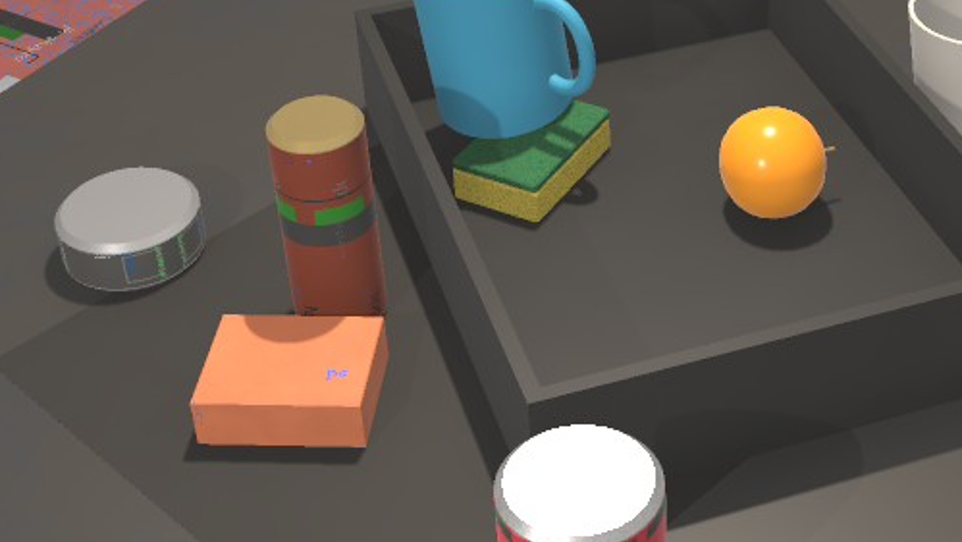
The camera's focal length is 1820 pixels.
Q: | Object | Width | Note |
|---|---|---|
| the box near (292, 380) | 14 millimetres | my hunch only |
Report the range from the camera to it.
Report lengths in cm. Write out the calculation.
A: True span ≈ 9.5 cm
Edges: (199, 379), (381, 382)
Span in pixels = sqrt((381 - 199)^2 + (382 - 379)^2) = 182 px
Distance from the camera = focal length * true span / span in pixels = 1820 * 9.5 / 182 = 95.0 cm
